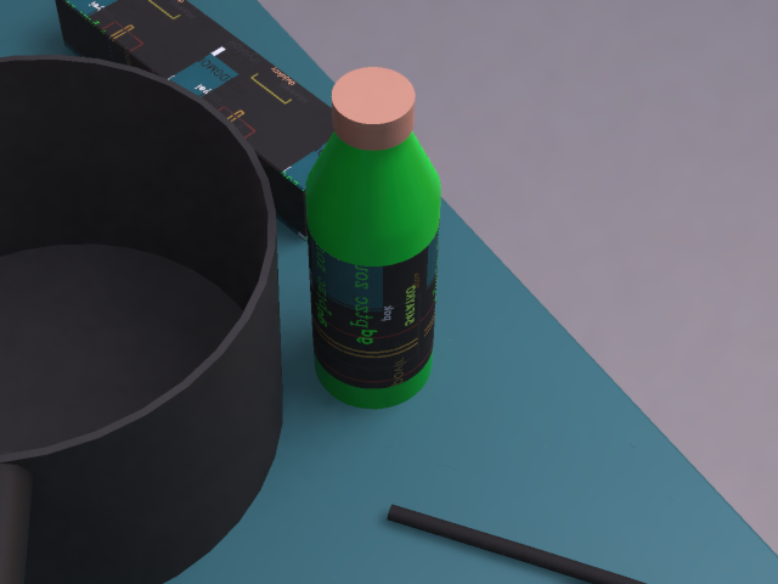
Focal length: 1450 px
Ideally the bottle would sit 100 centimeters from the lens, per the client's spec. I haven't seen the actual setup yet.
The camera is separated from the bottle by 54.5 centimeters.
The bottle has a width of 5 centimeters.
